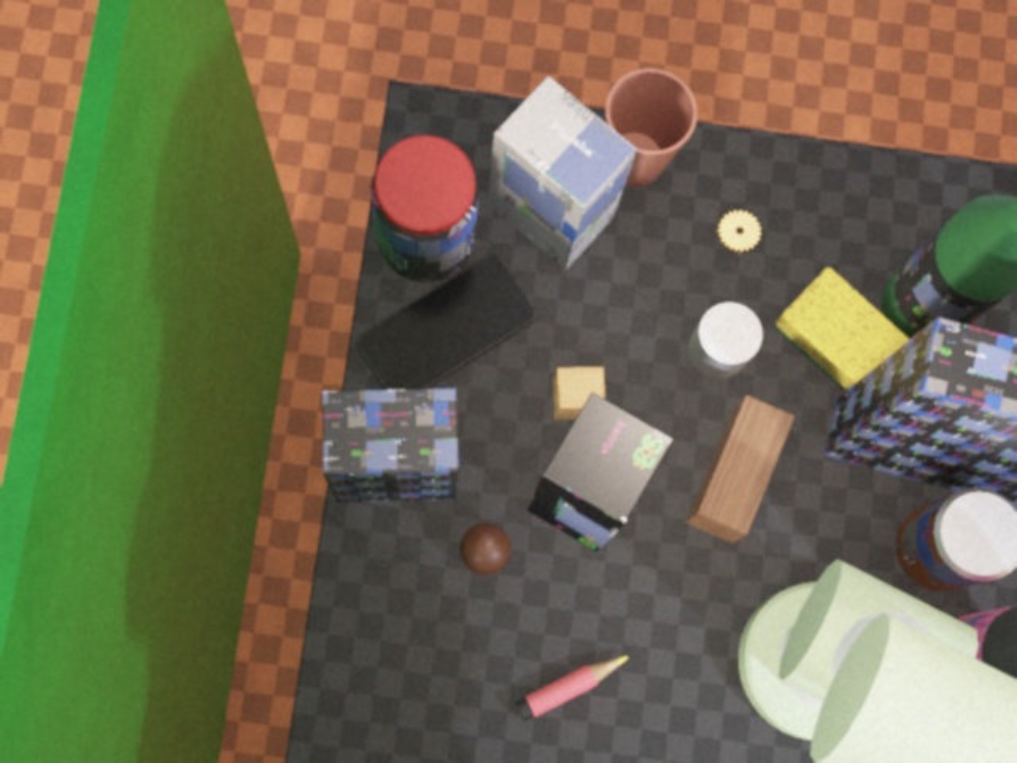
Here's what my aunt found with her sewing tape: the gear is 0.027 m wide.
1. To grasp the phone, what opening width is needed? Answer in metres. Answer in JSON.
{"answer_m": 0.055}
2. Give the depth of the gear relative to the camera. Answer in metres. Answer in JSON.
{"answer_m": 1.015}
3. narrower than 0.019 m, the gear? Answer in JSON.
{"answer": false}
